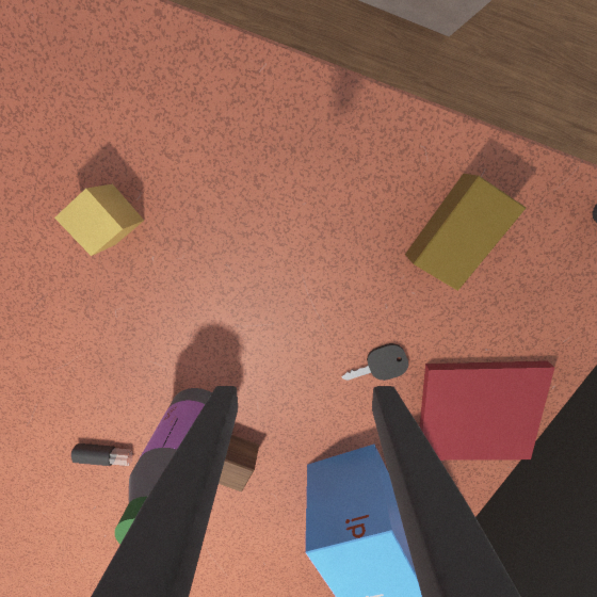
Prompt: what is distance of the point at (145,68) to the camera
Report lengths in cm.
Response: Roughly 19.3 centimeters

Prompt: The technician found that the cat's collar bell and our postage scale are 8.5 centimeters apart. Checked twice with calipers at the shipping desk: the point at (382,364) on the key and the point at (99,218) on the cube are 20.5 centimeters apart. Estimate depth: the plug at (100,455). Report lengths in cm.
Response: Roughly 29.1 centimeters

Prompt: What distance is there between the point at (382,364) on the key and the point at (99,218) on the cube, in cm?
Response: 20.5 centimeters

